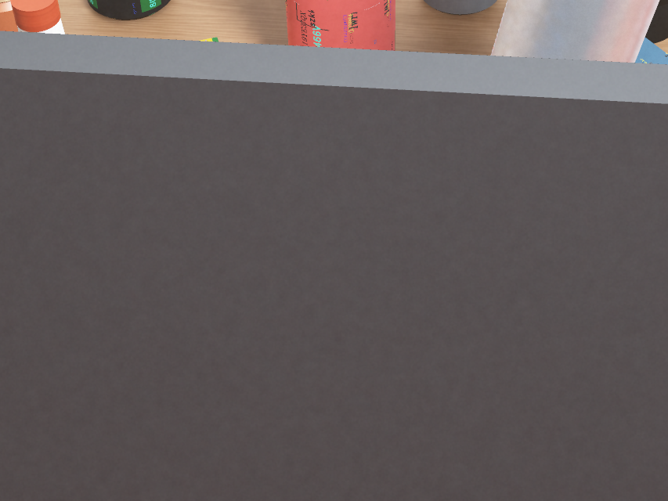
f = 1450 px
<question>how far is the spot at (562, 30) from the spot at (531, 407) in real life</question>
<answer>The Euclidean distance from the spot at (531, 407) to the spot at (562, 30) measures 10.5 inches.</answer>
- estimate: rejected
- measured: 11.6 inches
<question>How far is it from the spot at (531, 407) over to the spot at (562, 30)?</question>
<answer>The 3D distance between the spot at (531, 407) and the spot at (562, 30) comes to 11.6 inches.</answer>
